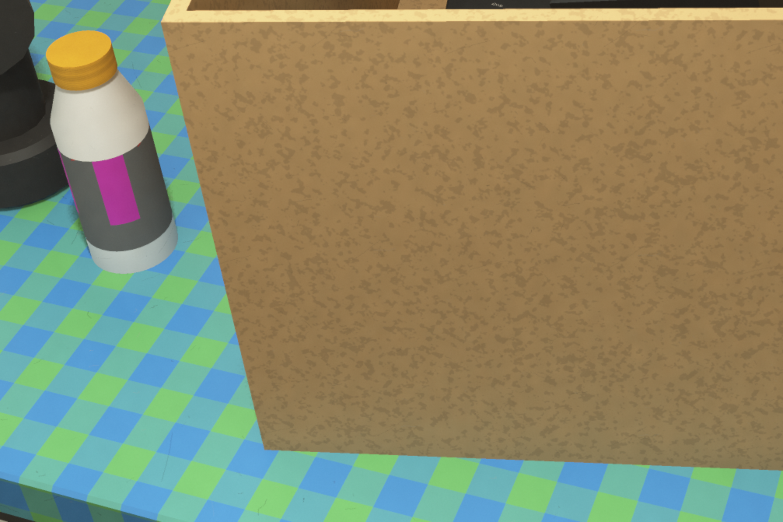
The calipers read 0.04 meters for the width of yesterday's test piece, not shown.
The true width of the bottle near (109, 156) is 0.04 meters.
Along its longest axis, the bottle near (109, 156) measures 0.13 meters.
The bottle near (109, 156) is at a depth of 0.7 meters.
